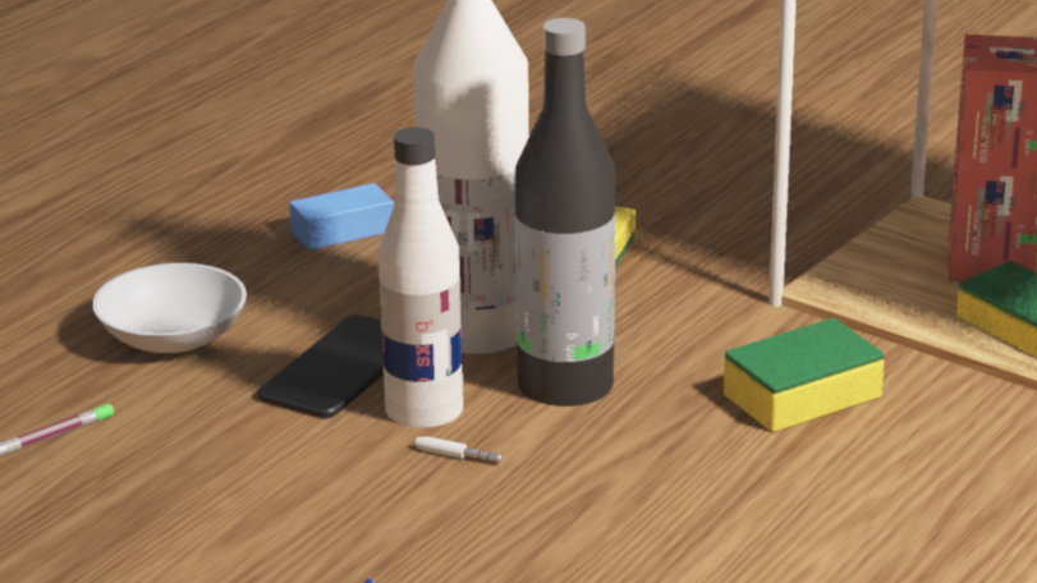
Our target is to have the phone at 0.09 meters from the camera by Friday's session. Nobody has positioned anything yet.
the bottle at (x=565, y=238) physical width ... 0.07 meters
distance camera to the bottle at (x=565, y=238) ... 1.93 meters
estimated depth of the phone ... 2.04 meters
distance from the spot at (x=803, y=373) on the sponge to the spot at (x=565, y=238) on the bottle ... 0.21 meters
